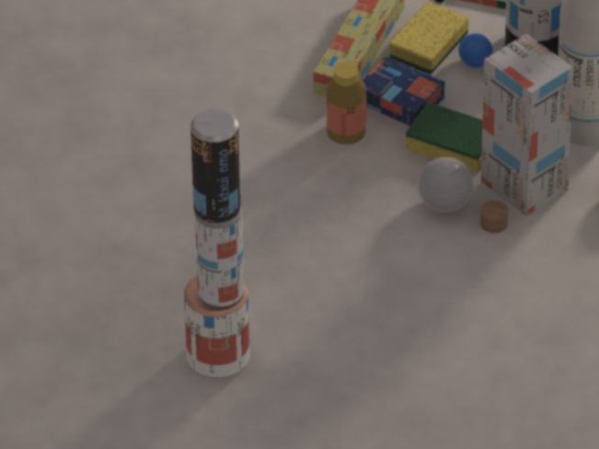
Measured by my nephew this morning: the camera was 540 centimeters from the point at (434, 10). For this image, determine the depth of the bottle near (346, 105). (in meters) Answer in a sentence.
The depth is 5.22m.

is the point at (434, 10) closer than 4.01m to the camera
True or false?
False.

